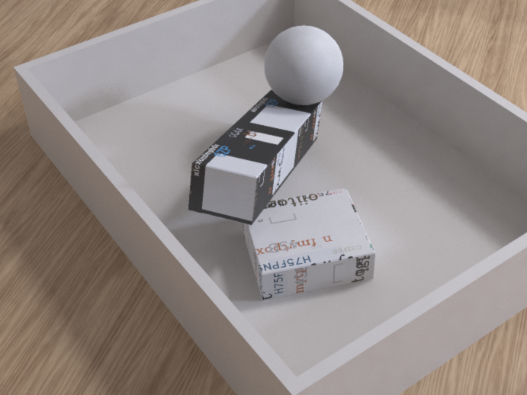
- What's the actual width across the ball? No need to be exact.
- 0.06 metres
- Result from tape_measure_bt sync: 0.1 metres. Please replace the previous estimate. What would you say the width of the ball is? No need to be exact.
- 0.1 metres
